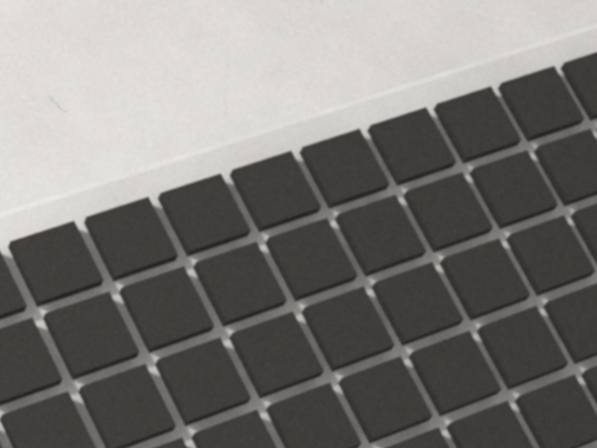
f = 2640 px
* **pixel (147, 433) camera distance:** 580 millimetres.
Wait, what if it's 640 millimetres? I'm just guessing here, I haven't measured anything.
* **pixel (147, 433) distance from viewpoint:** 580 millimetres.
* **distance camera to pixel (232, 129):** 643 millimetres.
